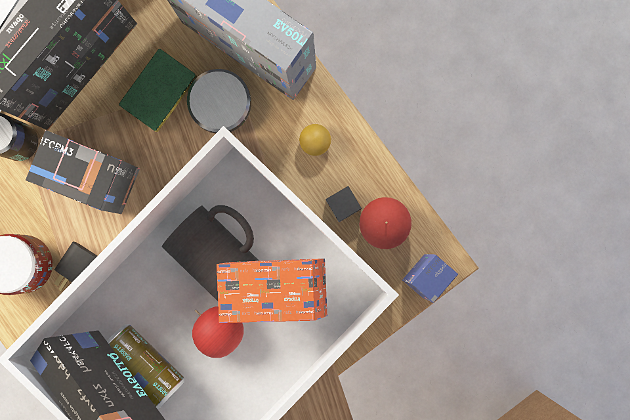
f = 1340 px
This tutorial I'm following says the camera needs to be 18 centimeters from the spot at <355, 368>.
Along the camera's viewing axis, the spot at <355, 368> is 263 centimeters out.
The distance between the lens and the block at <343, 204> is 179 centimeters.
